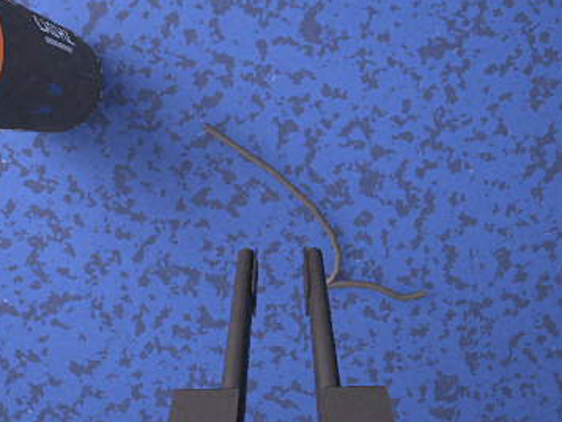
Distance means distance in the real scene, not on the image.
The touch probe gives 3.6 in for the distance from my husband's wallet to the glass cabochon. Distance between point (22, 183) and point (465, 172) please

11.4 in

